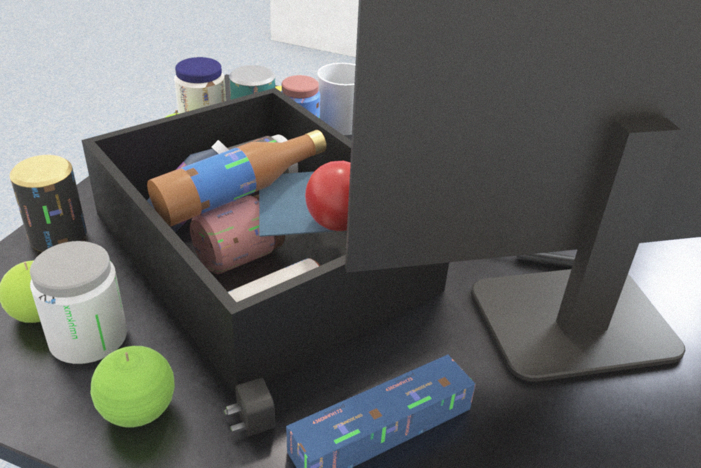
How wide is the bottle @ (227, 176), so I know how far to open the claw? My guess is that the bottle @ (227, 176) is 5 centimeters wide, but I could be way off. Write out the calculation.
Distance ≈ 85.9 cm
Edge pixels: (230, 150), (247, 194)
Apparent size = √((247 − 230)² + (194 − 150)²) = 47 px
Focal length ≈ 700 px
Real size = distance × apparent size / focal length = 85.9 × 47 / 700 = 5.8 cm
